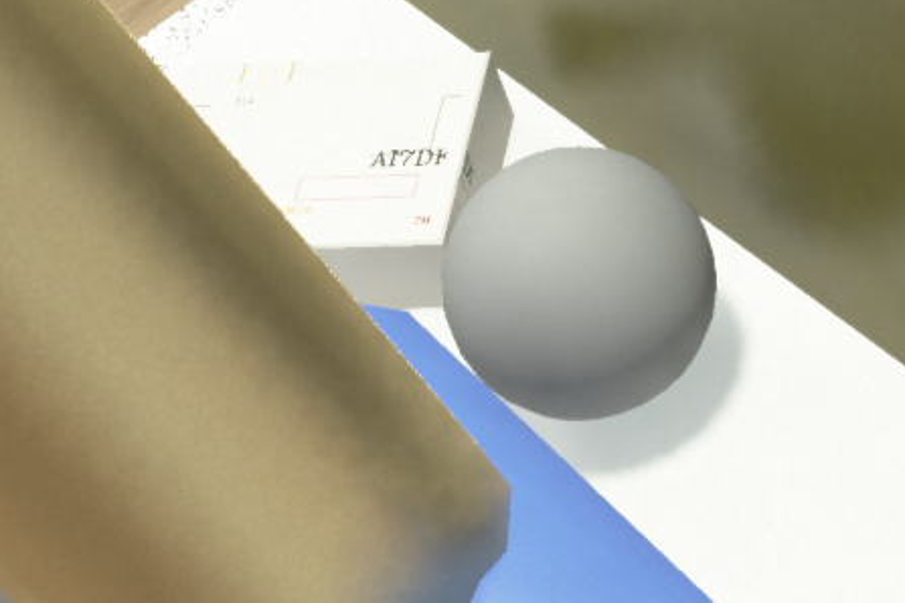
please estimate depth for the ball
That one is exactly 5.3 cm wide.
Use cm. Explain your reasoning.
Actual size ≈ 5.3 cm, as given
Opposite edges: (442, 283), (715, 283)
Apparent size = 715 − 442 = 273 px
Focal length ≈ 3220 px
Depth = focal length × actual size ÷ apparent size = 3220 × 5.3 ÷ 273 = 62.5 cm
